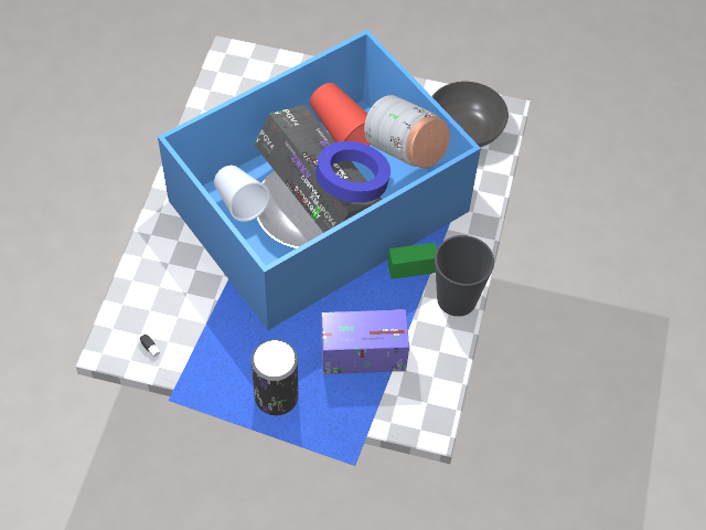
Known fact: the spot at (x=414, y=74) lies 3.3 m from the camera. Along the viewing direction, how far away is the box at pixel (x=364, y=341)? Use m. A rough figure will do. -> The camera is 1.8 m from the box at pixel (x=364, y=341).
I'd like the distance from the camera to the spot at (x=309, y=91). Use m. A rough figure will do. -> 2.1 m from the camera.
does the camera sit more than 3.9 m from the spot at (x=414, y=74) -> Nope.
